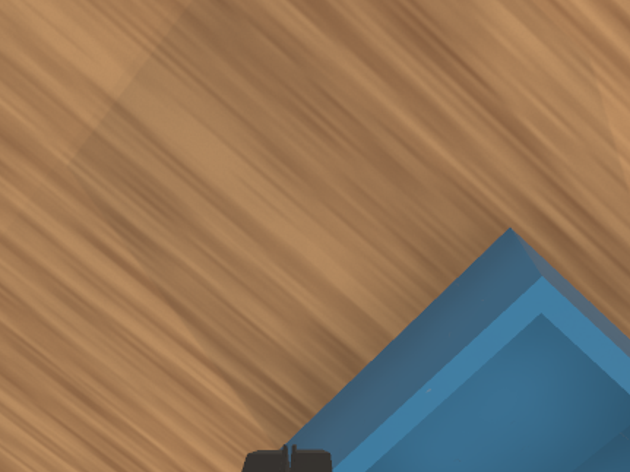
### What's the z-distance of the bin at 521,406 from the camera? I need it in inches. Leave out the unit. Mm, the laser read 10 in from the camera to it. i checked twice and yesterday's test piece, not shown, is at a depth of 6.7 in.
10

